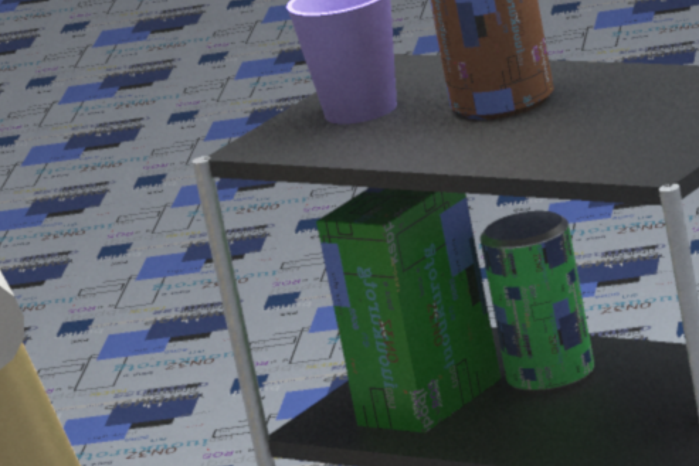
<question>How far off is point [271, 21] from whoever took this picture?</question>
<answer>4.98 metres.</answer>
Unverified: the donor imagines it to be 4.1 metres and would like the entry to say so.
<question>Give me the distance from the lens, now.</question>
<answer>4.98 metres.</answer>
